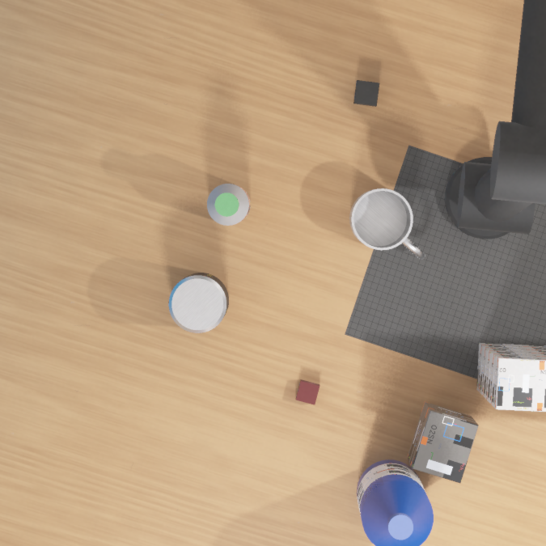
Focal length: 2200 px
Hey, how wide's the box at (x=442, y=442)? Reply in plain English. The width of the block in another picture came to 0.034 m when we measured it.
Roughly 0.08 m.

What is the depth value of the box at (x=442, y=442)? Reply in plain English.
2.8 m from the camera.

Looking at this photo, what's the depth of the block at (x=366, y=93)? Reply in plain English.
Estimated at 2.87 m.

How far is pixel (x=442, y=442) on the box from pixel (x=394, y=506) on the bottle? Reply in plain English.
That's roughly 0.18 m.

